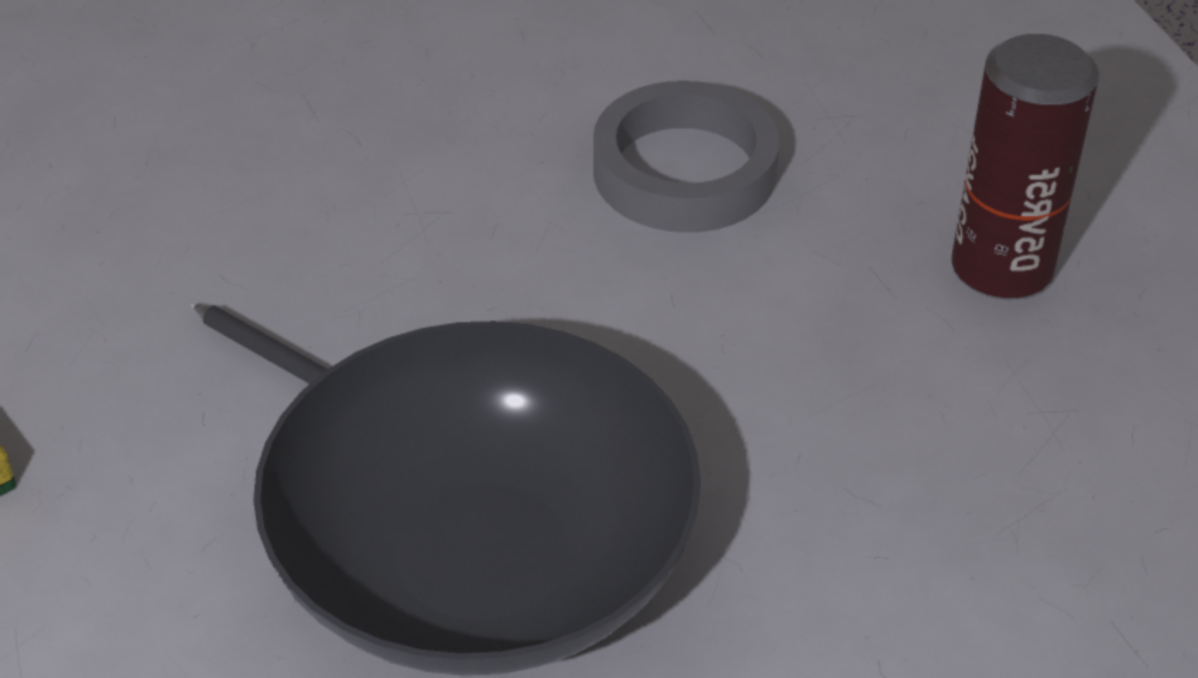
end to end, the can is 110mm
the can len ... 110mm
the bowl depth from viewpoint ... 712mm
